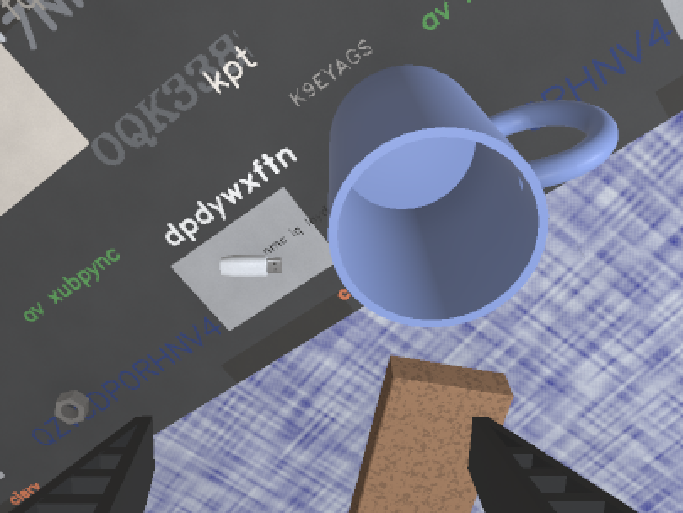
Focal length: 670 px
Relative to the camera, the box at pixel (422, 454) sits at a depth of 36.2 centimeters.
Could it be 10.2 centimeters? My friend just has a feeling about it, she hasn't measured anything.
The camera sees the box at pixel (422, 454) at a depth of 36.2 centimeters.
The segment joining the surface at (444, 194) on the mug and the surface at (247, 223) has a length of 9.6 centimeters.
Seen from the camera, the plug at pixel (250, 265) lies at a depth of 32.6 centimeters.
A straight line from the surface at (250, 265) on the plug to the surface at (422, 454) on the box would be 13.9 centimeters long.
